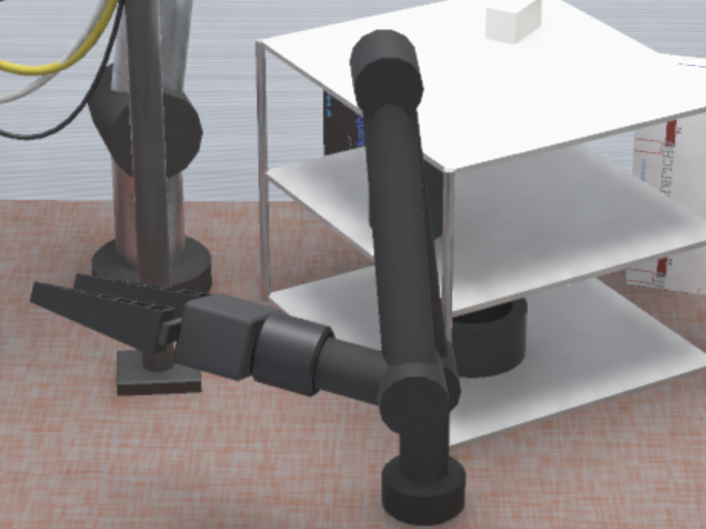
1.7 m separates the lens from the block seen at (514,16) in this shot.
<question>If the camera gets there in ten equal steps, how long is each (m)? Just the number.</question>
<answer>0.17</answer>
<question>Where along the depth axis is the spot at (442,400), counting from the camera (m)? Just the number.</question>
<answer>1.39</answer>
